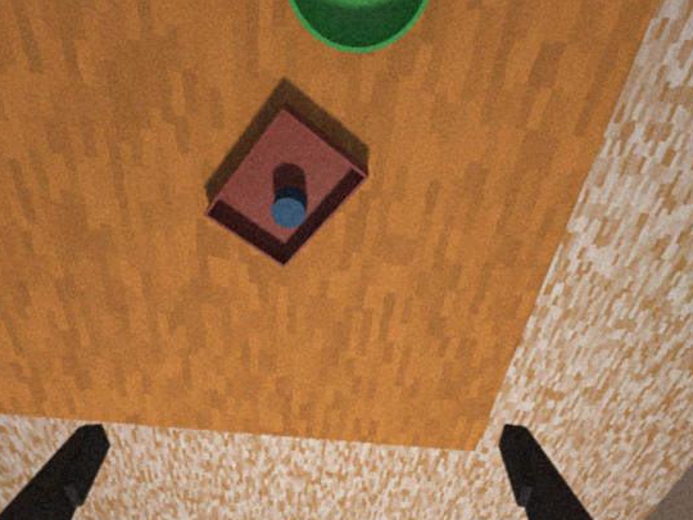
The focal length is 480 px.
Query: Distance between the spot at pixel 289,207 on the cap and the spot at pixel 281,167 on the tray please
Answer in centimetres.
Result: Approximately 3.1 cm.
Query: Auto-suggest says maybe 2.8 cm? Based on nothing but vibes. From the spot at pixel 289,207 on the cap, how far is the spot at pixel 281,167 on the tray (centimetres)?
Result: It comes to 3.1 cm.
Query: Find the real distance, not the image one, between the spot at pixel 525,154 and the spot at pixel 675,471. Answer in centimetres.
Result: That's roughly 216.8 cm.
